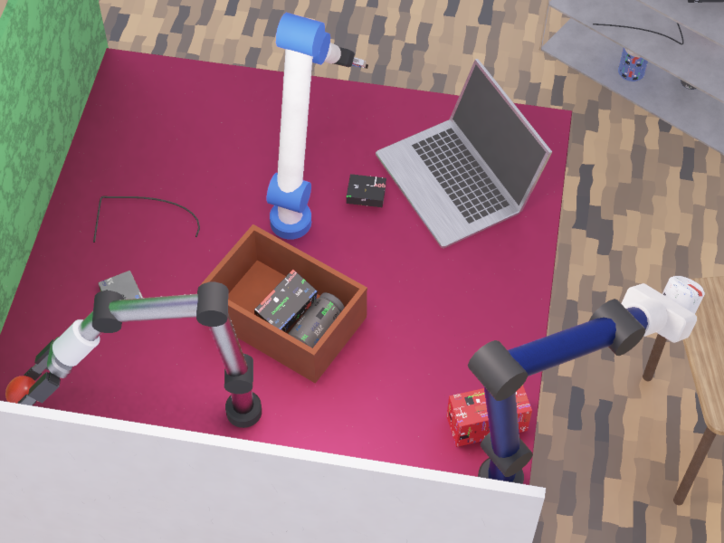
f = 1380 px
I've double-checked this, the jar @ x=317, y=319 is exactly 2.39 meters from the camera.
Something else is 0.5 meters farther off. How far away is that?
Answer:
That would be 2.89 meters.
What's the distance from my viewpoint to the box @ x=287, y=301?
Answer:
The z-distance from the camera to the box @ x=287, y=301 is 2.36 meters.
